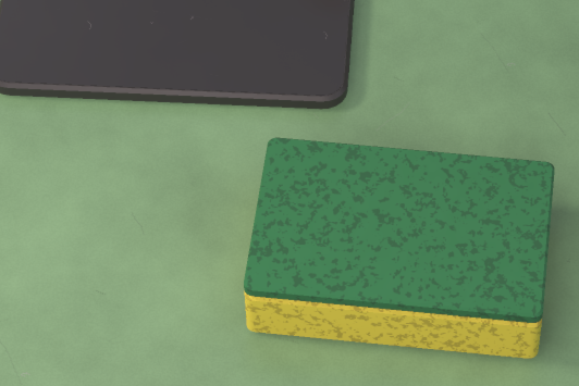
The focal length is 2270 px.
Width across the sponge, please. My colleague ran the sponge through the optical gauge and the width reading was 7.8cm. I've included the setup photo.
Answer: 7.8cm
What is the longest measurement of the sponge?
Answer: 11.2cm
